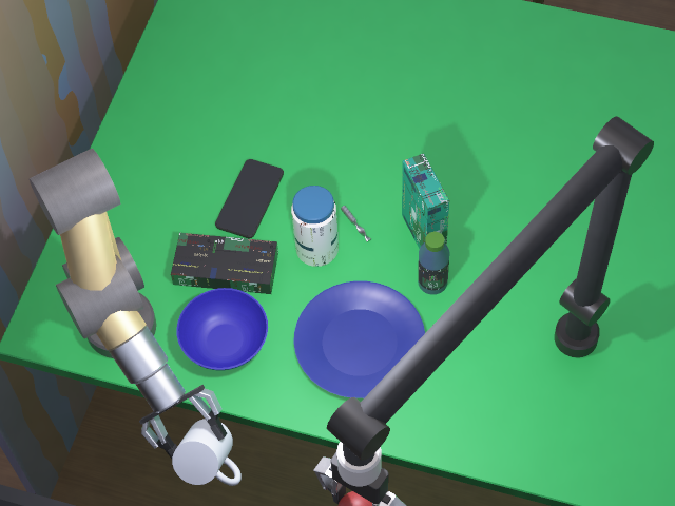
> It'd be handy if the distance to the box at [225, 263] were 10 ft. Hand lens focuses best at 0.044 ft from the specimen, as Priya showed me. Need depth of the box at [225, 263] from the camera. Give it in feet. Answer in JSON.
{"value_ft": 7.8}
